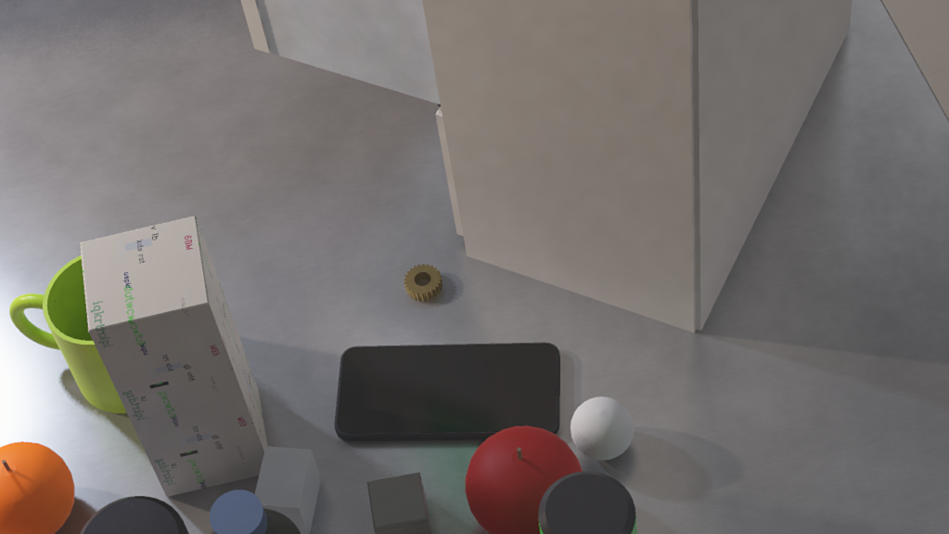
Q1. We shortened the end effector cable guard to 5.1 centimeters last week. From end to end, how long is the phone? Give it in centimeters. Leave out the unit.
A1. 14.7

